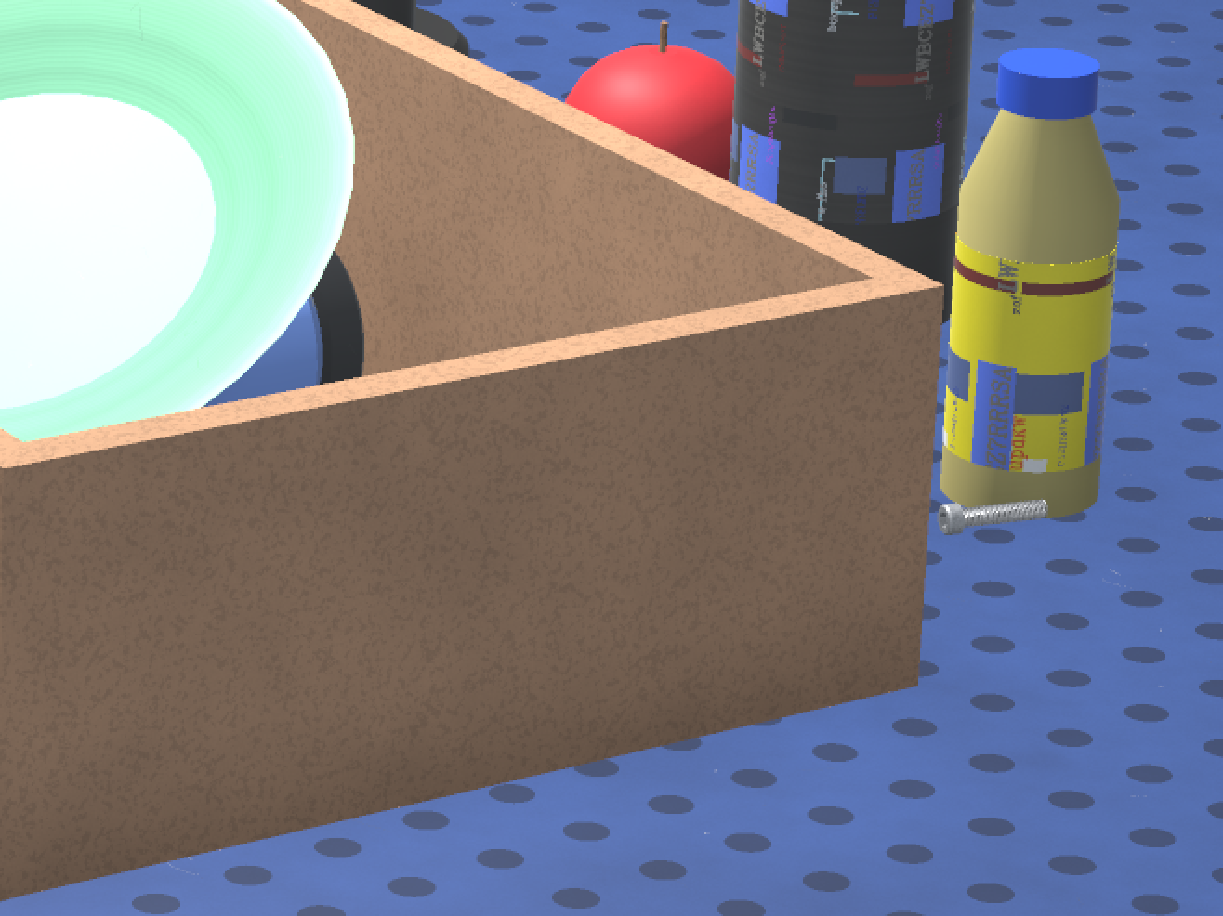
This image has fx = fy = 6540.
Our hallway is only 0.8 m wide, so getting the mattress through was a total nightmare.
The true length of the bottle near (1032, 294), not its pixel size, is 0.14 m.
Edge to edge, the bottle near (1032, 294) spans 0.05 m.
